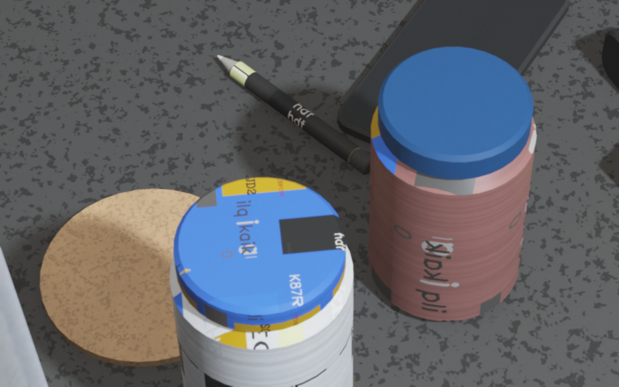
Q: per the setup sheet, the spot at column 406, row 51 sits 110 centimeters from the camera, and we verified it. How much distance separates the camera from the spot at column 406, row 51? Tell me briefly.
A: Based on your figure, 110 centimeters.
